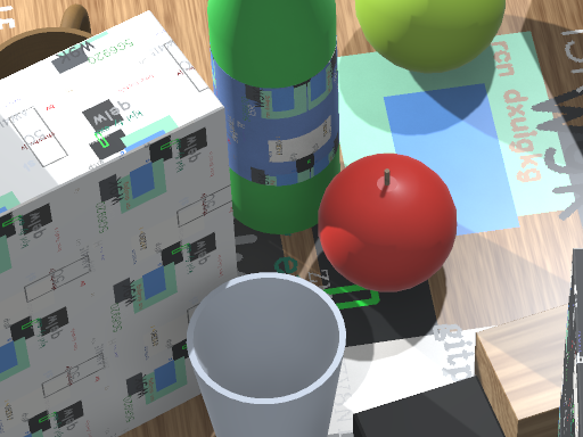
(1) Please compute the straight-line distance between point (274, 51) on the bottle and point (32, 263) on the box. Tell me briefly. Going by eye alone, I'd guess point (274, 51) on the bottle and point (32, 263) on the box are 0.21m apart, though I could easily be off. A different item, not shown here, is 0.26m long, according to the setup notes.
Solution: approx 0.17m
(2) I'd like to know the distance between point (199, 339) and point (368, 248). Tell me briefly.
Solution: About 0.11m.
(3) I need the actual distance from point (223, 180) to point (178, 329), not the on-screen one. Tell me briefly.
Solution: It's about 0.1m.
